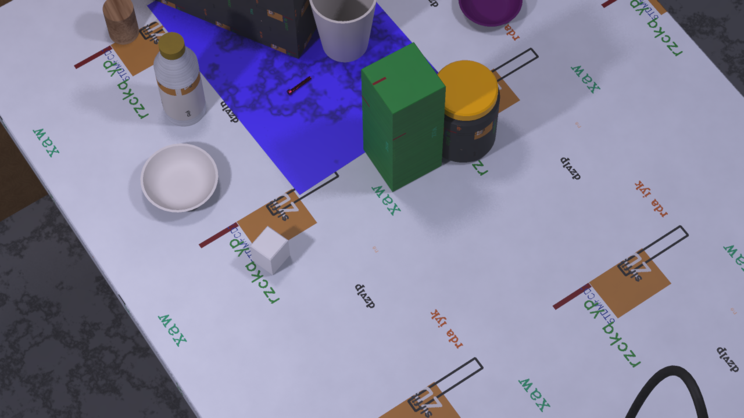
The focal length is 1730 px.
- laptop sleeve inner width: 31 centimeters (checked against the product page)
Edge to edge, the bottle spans 5 centimeters.
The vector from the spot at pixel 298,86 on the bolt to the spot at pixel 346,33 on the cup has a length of 10 centimeters.
